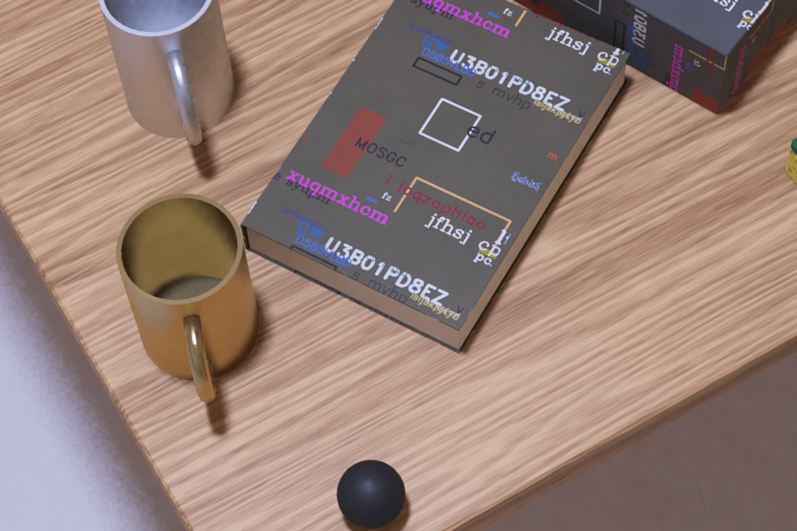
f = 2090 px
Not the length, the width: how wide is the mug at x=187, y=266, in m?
0.071 m
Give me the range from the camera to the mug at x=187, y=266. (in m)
1.287 m
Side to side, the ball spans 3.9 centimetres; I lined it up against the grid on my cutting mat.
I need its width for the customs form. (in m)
0.039 m
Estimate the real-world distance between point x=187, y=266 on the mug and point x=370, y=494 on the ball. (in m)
0.2 m
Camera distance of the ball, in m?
1.188 m
